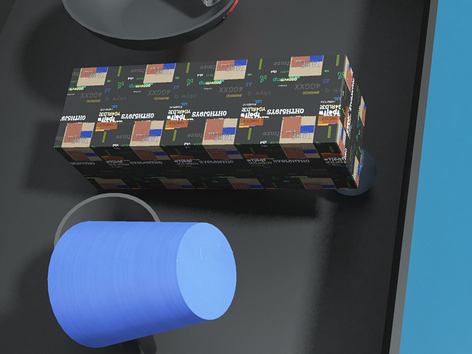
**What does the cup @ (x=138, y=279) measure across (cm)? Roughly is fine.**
7 cm

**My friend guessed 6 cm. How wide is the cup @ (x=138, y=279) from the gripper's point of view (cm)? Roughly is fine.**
7 cm

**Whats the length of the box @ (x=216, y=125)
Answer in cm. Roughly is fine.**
23 cm

